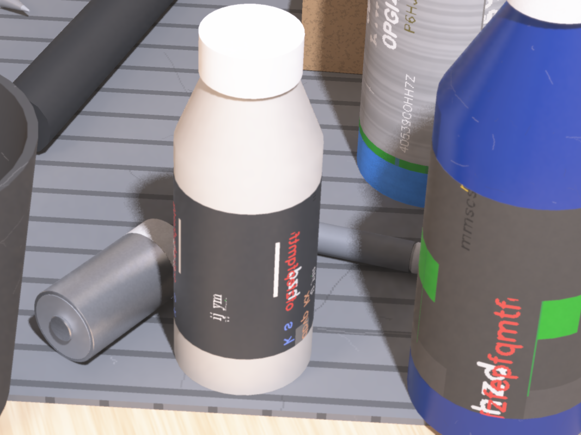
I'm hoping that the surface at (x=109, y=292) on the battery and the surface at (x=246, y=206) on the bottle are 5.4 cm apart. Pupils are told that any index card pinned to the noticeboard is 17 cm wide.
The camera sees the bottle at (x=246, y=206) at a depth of 51.6 cm.
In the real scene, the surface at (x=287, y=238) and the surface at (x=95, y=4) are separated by 20.7 cm, point to point.
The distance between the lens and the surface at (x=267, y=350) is 55.1 cm.
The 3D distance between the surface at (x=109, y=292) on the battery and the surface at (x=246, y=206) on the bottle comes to 6.9 cm.
